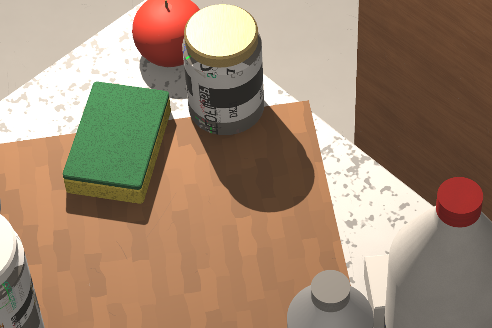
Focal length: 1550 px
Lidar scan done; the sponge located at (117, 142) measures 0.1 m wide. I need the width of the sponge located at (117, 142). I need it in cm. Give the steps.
Real size = 10.0 cm, as given
So the width is 10.0 cm.
